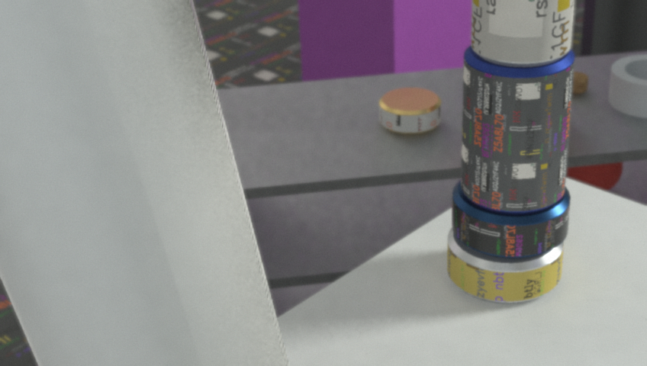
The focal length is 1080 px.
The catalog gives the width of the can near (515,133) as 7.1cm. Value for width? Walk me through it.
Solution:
True size = 7.1 cm (given)
There's nothing to calculate: the width is 7.1 cm.
